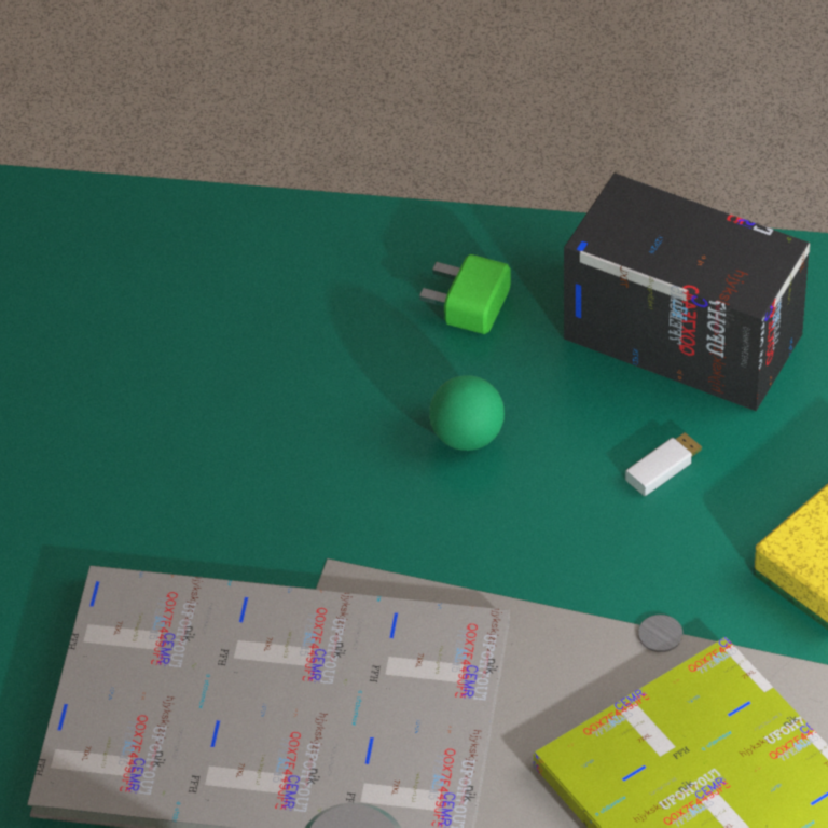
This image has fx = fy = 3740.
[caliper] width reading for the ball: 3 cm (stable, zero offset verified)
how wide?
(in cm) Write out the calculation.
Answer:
Real span ≈ 3.0 cm (as stated)
So the width is 3.0 cm.
